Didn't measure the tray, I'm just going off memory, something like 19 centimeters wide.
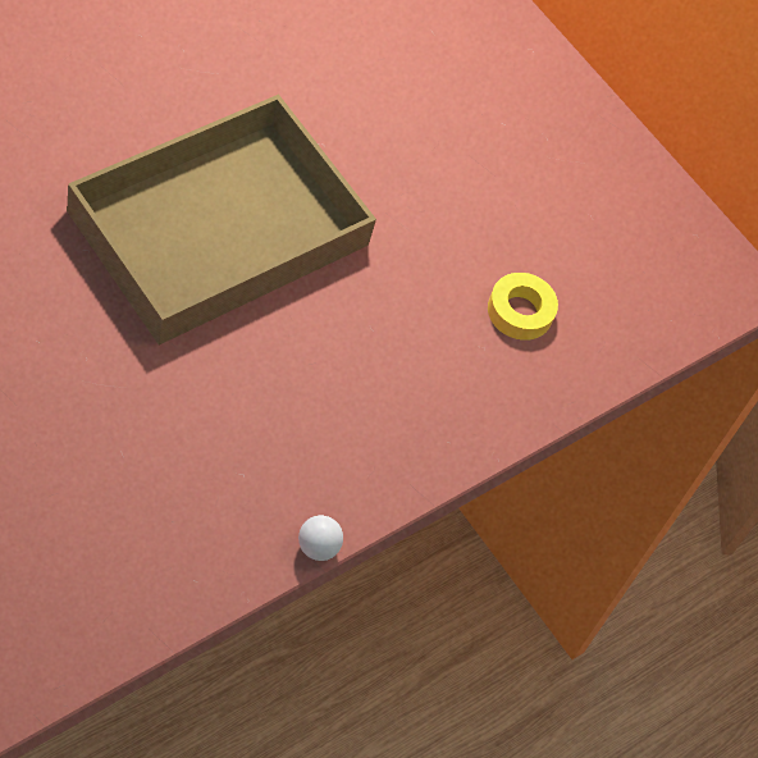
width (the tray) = 23 centimeters
